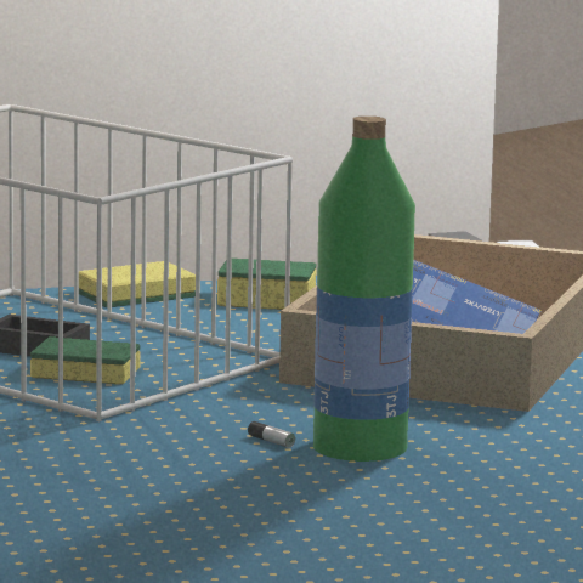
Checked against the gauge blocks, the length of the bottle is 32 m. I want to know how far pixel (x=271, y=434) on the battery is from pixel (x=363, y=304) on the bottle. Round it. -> 17 cm
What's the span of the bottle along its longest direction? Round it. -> That 32 m doesn't fit this picture. I'd estimate 32 cm.
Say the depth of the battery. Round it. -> 239 cm
